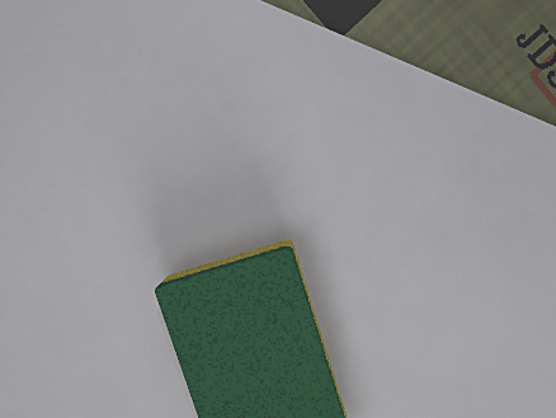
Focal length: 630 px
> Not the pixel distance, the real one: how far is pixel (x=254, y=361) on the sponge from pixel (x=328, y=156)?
Roughly 4.2 in.
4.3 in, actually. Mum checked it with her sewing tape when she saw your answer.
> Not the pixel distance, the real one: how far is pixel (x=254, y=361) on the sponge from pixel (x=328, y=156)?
4.3 in
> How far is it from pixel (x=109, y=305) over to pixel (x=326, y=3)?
I get 7.5 in.
